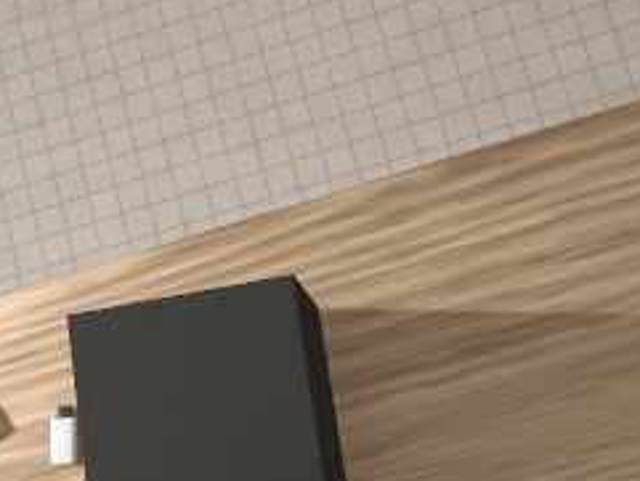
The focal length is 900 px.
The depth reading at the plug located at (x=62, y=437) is 46 cm.
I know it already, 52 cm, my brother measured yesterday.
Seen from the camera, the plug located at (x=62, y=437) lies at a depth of 52 cm.
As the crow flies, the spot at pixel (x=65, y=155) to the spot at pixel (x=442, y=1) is 72 cm.
